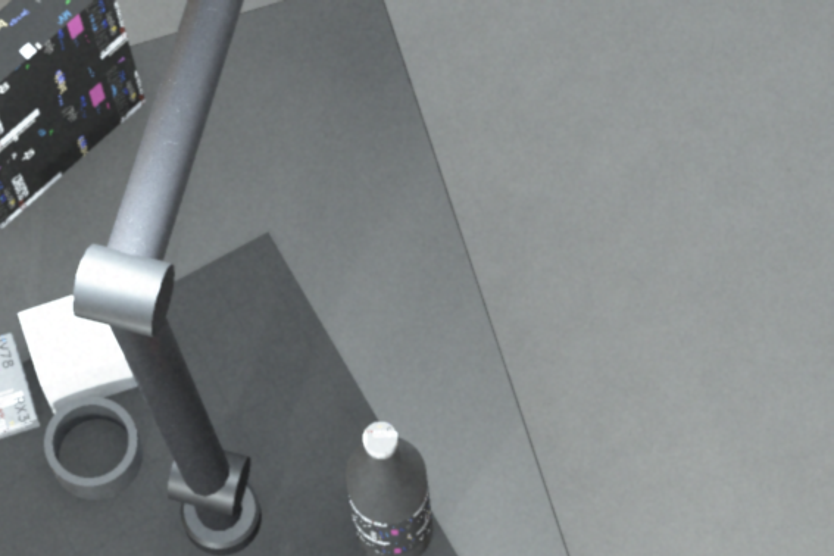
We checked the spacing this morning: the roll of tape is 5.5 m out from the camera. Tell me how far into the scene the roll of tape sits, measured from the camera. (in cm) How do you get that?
Distance from the camera = 550.0 cm (your figure)
Answer: 550.0 cm
